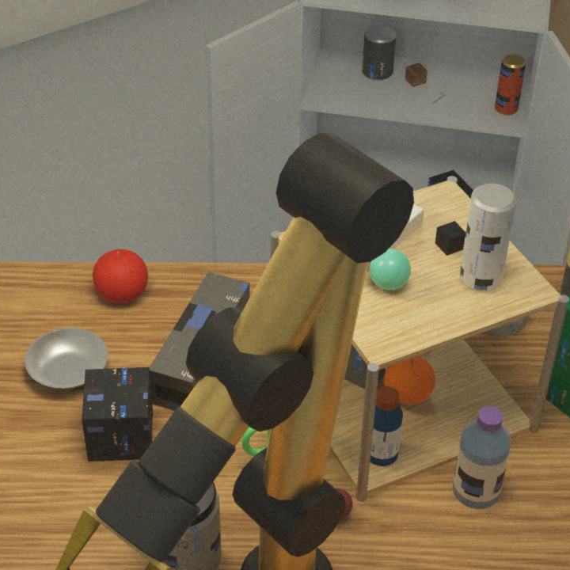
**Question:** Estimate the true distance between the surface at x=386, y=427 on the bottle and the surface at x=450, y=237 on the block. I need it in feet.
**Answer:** That's roughly 0.8ft.

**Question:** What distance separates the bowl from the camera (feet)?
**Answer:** Estimated at 5.9ft.

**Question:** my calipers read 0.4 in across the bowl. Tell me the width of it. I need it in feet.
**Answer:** Roughly 0.4ft. The 0.4 in figure must have the wrong number or unit.

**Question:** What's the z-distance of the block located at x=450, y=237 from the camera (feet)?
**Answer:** Roughly 5.2ft from the viewpoint.

